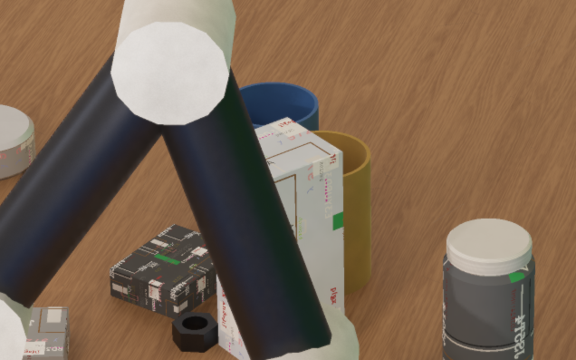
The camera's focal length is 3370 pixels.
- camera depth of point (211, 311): 2.7 metres
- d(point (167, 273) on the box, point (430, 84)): 0.4 metres
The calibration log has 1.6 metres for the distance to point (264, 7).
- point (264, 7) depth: 1.6 metres
